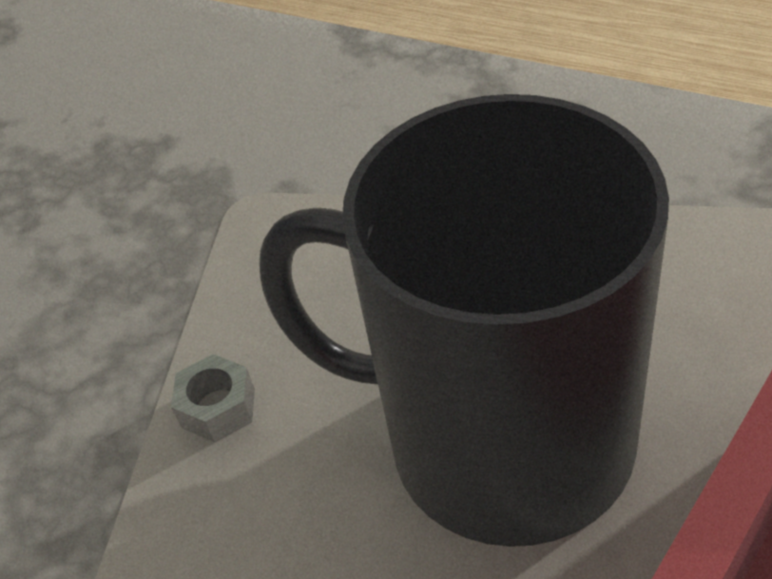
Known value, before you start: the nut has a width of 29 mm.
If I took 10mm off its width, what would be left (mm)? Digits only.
19
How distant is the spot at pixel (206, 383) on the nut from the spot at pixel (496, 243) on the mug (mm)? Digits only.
121
